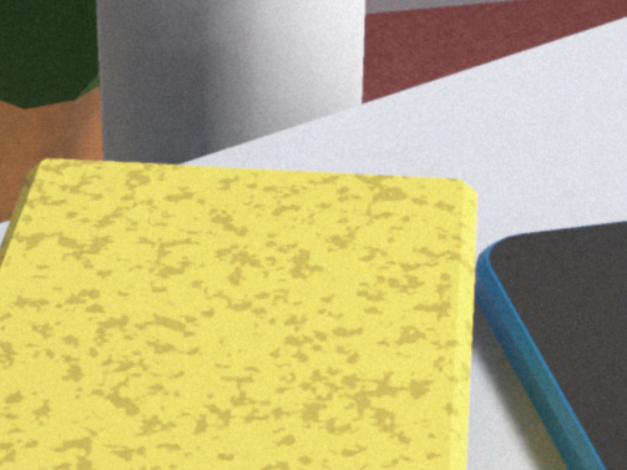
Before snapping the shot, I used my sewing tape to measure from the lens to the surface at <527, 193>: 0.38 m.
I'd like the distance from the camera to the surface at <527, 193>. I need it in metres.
Depth: 0.38 m.
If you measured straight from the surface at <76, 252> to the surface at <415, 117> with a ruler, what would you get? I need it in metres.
It comes to 0.122 m.
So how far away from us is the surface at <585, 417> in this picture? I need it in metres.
The depth is 0.311 m.
